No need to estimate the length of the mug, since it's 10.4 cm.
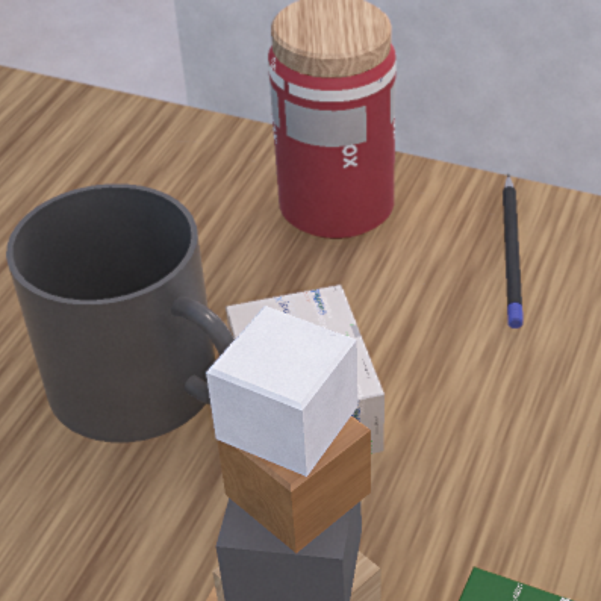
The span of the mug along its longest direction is 10.4 cm.
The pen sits 56.2 cm from the camera.
